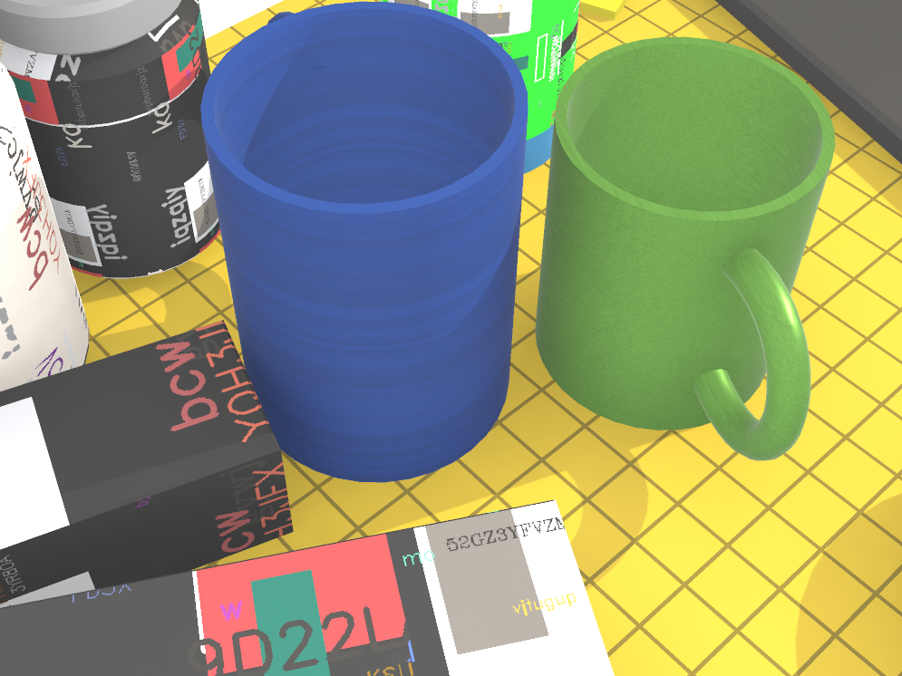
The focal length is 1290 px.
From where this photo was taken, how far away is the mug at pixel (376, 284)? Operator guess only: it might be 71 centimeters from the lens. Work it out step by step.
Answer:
Real size ~ 7.1 cm
Edge pixels: (222, 241), (518, 241)
Size in the image = 518 - 222 = 296 px
Depth = focal length * real size / size in the image = 1290 * 7.1 / 296 = 30.9 cm
